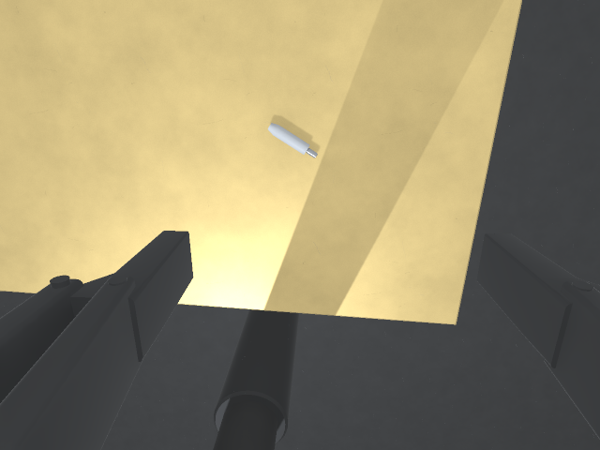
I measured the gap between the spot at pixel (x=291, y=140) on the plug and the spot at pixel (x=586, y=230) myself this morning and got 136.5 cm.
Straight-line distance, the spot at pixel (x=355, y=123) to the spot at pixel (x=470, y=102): 10.6 cm.
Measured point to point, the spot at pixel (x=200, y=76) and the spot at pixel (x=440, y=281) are 31.9 cm apart.
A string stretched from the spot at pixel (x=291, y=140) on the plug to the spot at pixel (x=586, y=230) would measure 136.5 cm.
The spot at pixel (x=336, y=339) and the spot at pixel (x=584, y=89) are 115.9 cm apart.
